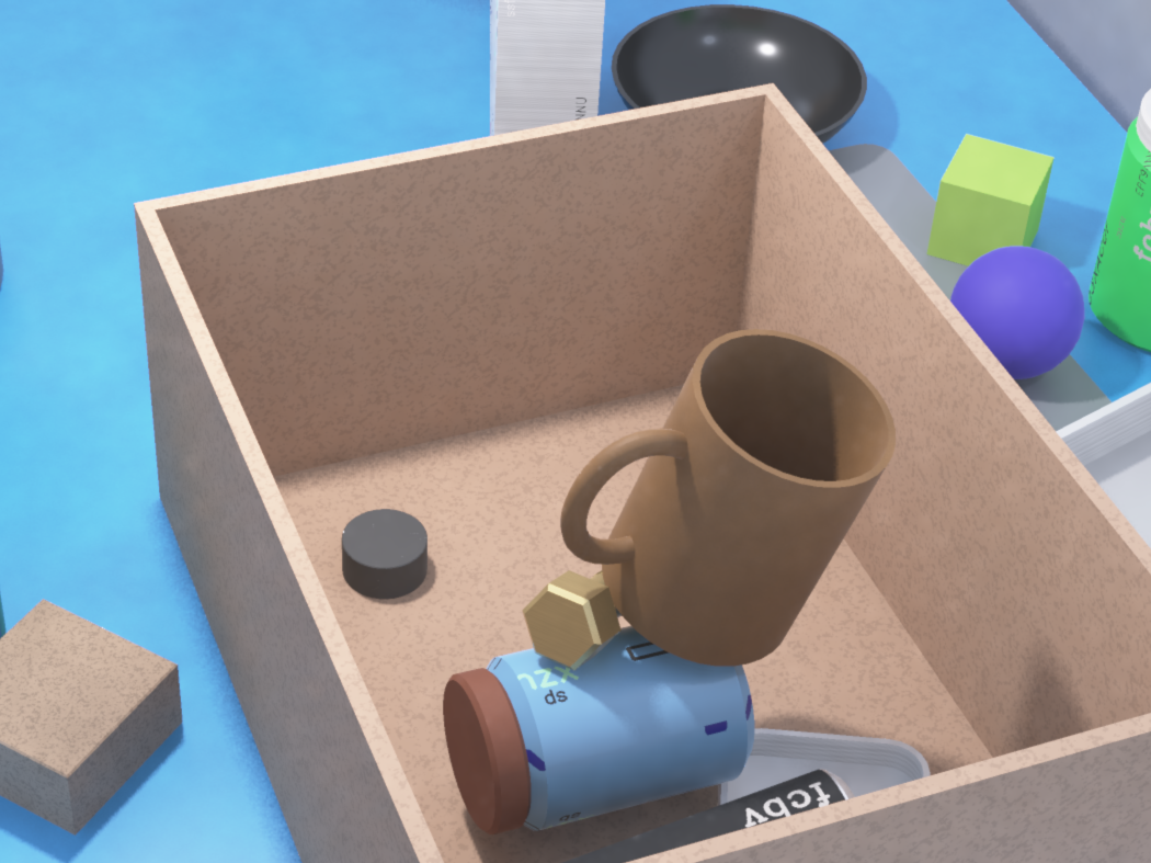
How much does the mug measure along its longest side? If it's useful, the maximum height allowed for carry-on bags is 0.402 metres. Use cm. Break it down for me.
Depth: about 92.6 cm
Edge pixels: (637, 629), (810, 341)
Size in pixels = sqrt((810 - 637)^2 + (629 - 341)^2) = 336 px
Focal length: about 2400 px
True size = depth * size in pixels / focal length = 92.6 * 336 / 2400 = 13.0 cm
